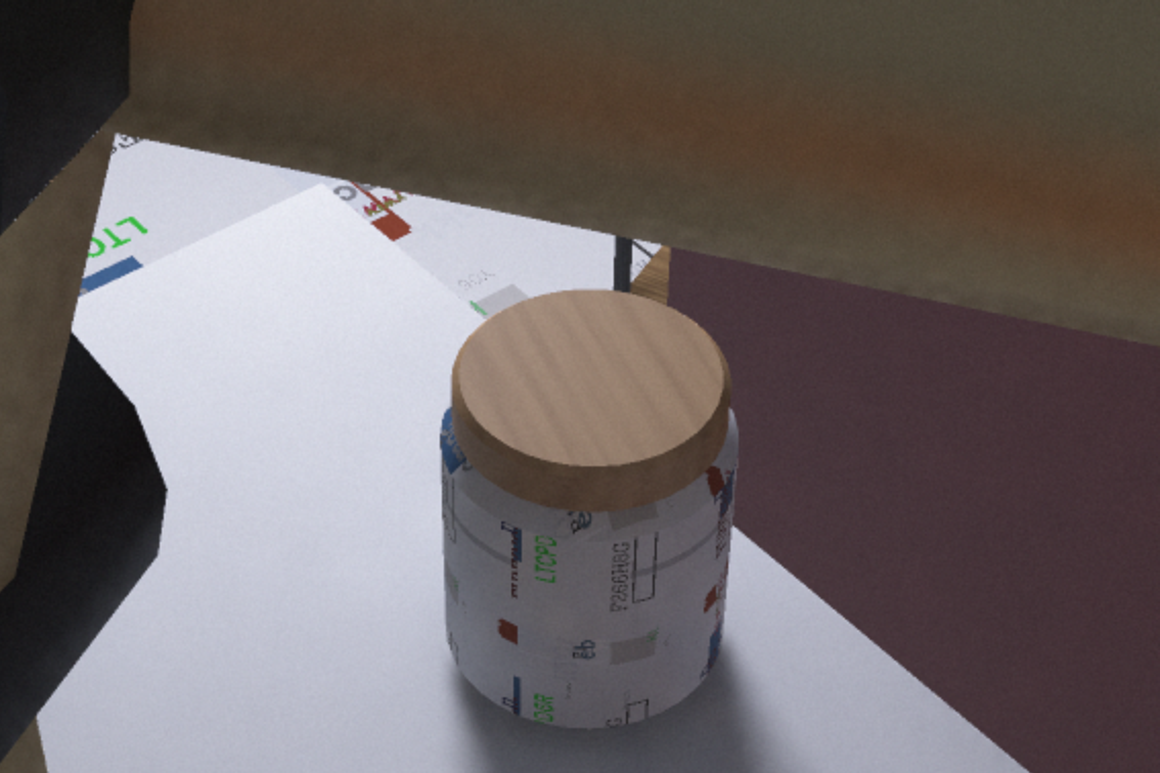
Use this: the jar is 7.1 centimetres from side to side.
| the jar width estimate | 7.1 centimetres |
